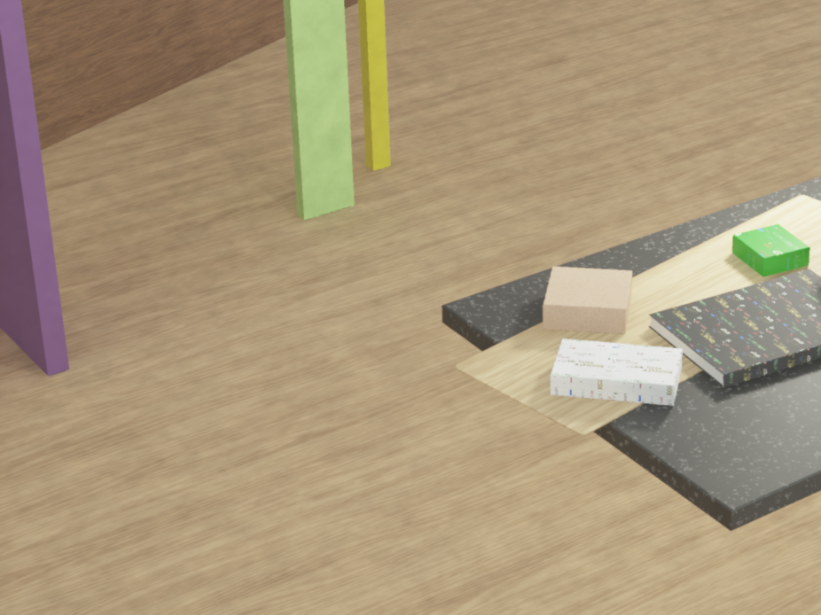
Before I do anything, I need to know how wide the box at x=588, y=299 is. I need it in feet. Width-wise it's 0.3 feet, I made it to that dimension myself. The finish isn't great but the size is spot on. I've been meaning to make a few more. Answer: 0.3
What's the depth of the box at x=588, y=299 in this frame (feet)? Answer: 7.1
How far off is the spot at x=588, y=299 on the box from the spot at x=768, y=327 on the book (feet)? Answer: 0.6
